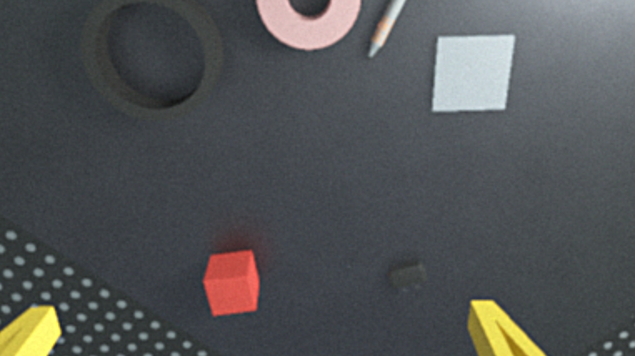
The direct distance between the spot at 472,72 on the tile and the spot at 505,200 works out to 0.124 m.
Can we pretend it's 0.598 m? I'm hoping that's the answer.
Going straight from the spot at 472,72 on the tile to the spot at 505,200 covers 0.124 m.
